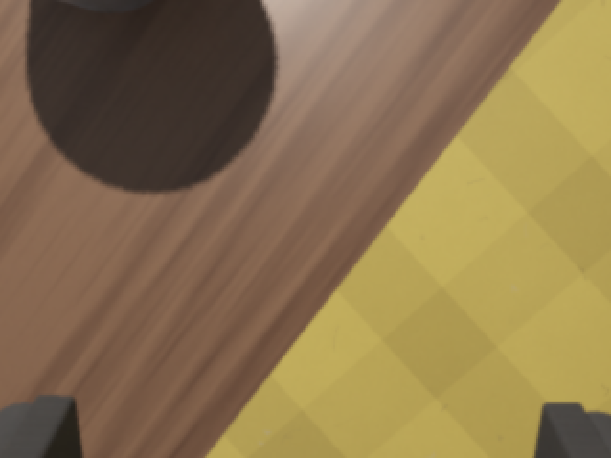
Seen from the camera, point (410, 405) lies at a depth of 22 centimetres.
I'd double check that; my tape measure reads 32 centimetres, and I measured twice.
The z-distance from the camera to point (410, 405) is 32 centimetres.
